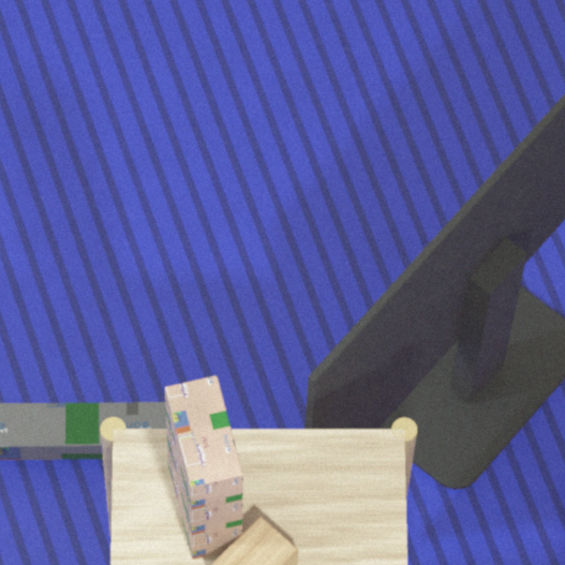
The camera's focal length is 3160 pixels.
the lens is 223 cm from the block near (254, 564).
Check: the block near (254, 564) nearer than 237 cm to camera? Yes.
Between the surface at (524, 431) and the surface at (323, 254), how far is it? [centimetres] 24 cm.
